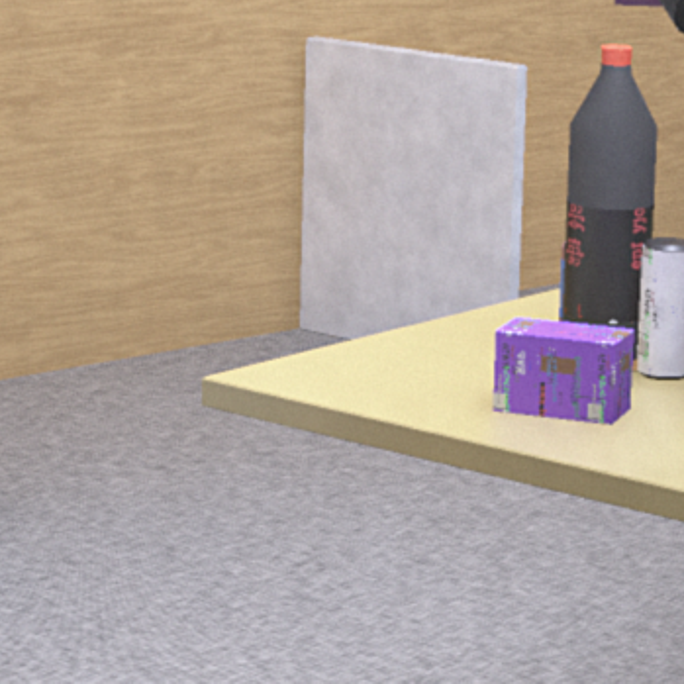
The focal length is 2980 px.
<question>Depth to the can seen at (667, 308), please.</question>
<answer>2.89 meters</answer>
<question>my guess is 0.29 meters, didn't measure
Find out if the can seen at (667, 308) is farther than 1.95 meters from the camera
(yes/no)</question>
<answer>yes</answer>
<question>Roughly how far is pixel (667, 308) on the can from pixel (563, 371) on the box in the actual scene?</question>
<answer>0.19 meters</answer>
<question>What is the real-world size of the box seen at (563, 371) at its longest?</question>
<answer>0.13 meters</answer>
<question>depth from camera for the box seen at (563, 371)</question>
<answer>2.74 meters</answer>
